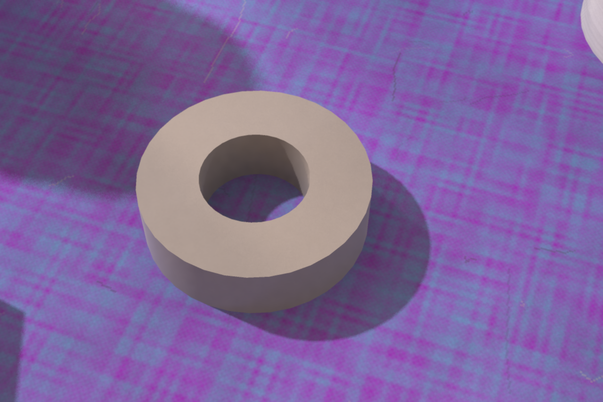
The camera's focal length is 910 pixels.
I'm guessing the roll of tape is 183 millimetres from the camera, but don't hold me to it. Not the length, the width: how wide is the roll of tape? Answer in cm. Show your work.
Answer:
Depth ≈ 25.4 cm
Edges: (135, 190), (369, 212)
Size in the image = √((369 − 135)² + (212 − 190)²) = 235 px
Real size = depth × size in the image ÷ focal length = 25.4 × 235 ÷ 910 = 6.6 cm
